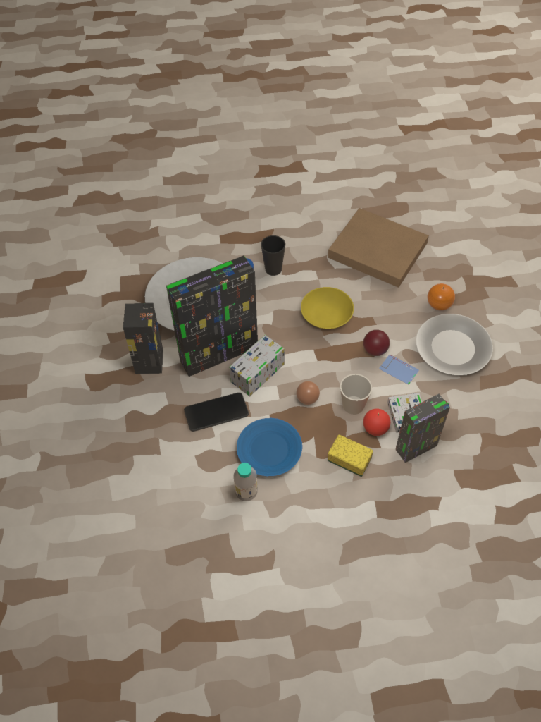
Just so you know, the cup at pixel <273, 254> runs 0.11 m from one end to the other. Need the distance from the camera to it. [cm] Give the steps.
True span ≈ 11.0 cm (your figure)
Edge pixels: (272, 235), (272, 275)
Span in pixels = 275 - 235 = 40 px
Focal length ≈ 790 px
Depth = focal length × true span / span in pixels = 790 × 11.0 / 40 = 217.2 cm
